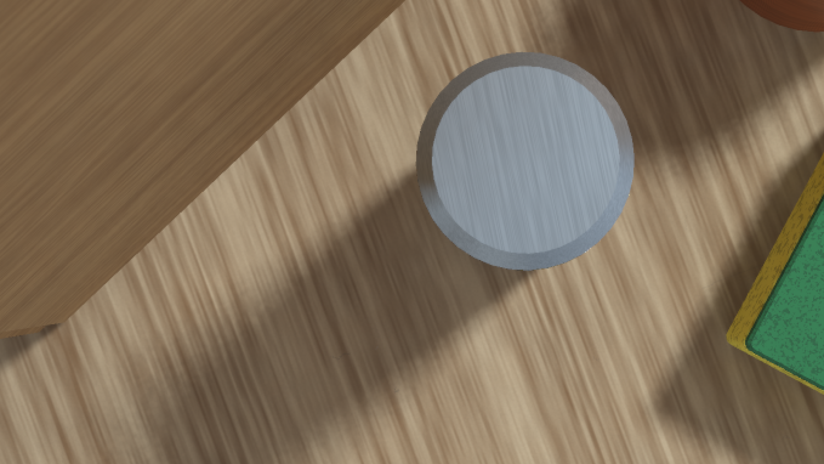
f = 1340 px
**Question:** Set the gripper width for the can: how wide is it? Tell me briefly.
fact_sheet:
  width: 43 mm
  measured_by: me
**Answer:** In reality, the can is 43 mm wide.

